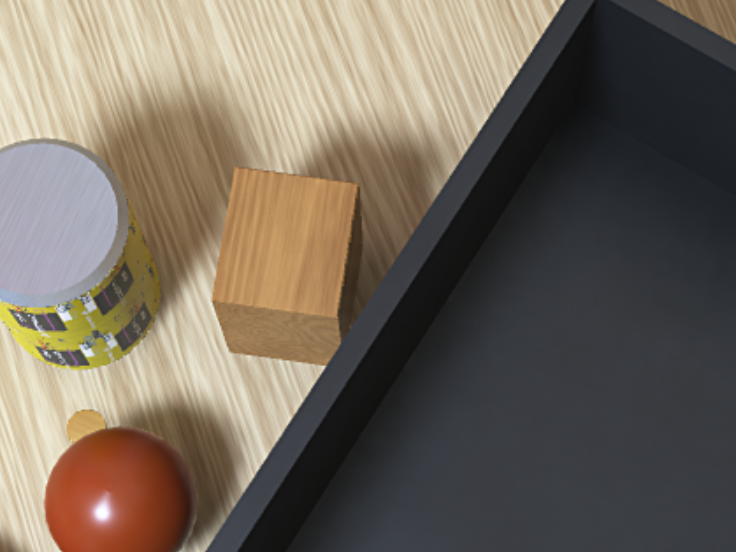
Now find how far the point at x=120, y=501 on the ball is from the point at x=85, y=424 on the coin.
8.5 centimeters

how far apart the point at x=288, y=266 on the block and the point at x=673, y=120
19.6 centimeters

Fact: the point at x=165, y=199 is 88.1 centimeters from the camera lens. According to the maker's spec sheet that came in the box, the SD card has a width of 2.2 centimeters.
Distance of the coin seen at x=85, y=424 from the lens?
84.6 centimeters

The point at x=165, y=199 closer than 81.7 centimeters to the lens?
No

